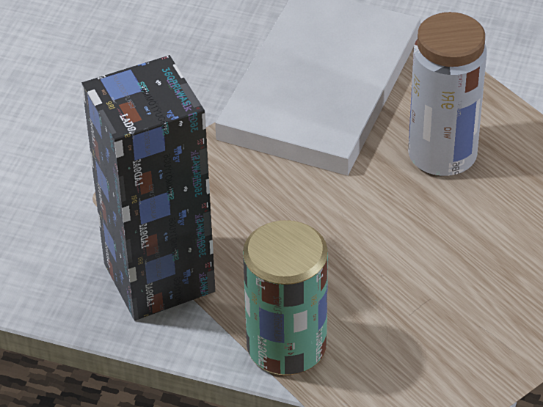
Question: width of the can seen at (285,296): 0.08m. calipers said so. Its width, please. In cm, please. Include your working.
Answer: Actual span = 8.0 cm (given)
There's nothing to calculate: the width is 8.0 cm.
